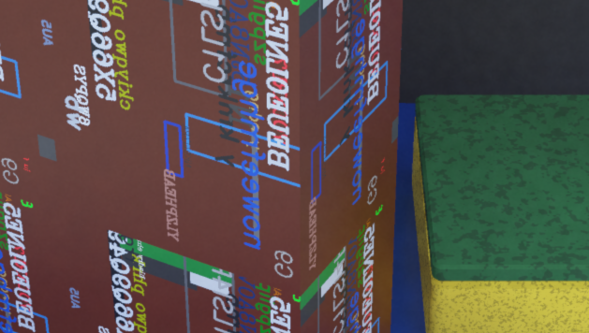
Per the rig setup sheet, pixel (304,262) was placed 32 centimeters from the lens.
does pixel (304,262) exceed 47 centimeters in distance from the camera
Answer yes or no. no
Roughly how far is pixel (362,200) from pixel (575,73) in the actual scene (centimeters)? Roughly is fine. 16
